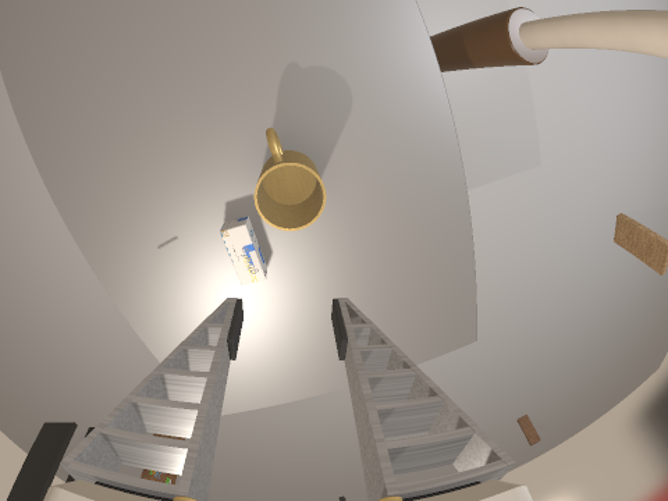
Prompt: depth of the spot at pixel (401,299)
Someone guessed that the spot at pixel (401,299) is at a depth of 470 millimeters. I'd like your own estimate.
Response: 519 millimeters

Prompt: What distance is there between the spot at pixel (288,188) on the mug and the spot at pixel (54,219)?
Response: 1330 millimeters

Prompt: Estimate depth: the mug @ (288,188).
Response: 407 millimeters

